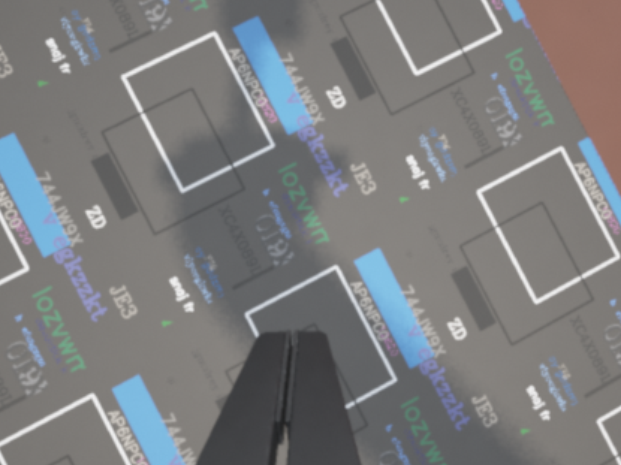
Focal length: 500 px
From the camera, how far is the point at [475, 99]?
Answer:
0.301m
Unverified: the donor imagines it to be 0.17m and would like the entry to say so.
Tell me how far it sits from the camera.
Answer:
0.301m
